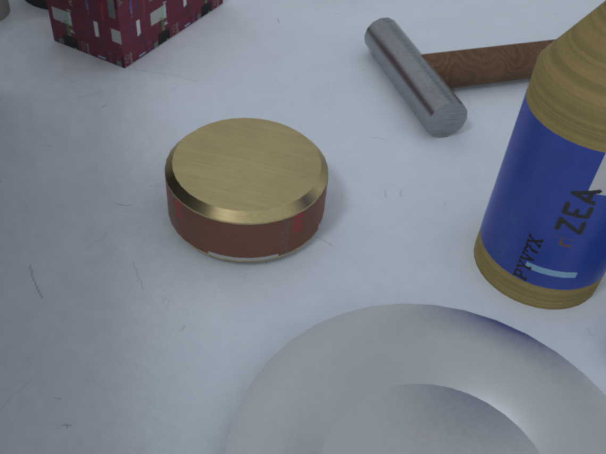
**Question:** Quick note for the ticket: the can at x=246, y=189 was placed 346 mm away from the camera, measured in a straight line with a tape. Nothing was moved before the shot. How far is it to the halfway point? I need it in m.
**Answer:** 0.173 m.

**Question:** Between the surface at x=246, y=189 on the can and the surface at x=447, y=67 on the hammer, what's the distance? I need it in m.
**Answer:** 0.196 m.

